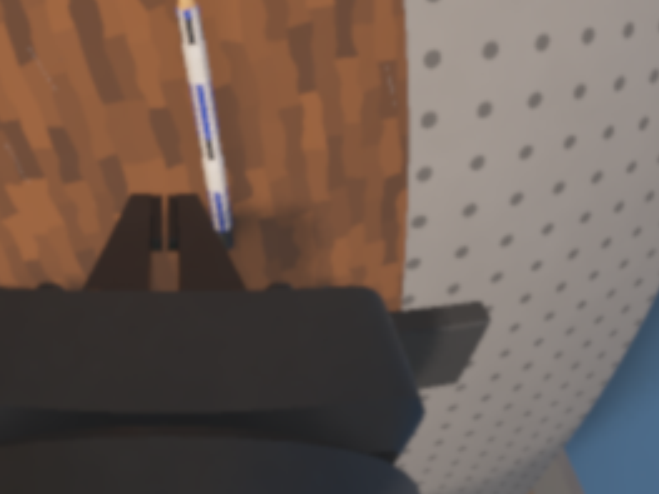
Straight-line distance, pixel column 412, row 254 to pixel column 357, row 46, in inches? 5.2 inches
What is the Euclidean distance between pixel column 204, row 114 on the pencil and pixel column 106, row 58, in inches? 1.8 inches
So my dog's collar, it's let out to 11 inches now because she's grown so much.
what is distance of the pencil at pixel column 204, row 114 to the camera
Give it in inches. 8.7 inches
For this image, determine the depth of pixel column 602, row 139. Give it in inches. 12.2 inches
